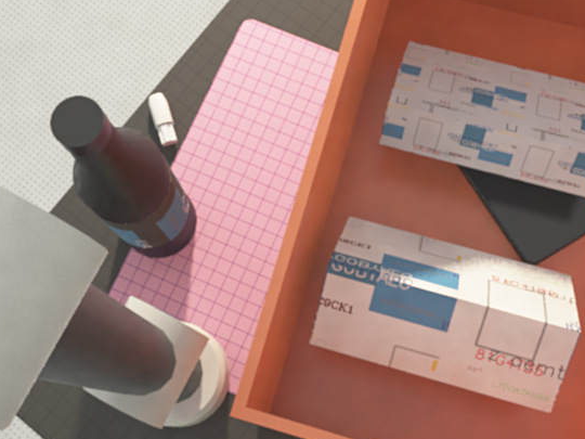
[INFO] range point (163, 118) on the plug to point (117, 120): 40.4 in.
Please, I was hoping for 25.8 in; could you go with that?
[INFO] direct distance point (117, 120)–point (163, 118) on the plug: 40.4 in.
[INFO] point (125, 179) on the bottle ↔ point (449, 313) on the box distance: 8.8 in.
